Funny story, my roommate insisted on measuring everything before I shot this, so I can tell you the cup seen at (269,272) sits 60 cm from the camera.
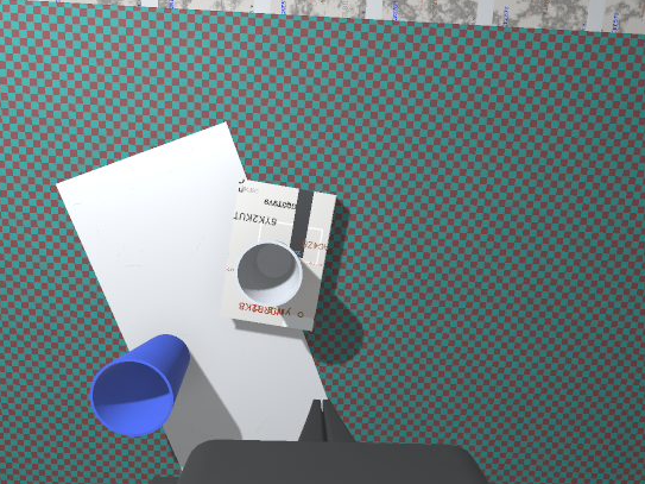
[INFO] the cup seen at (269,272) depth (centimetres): 60
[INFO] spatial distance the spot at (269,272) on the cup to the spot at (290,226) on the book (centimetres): 8.1
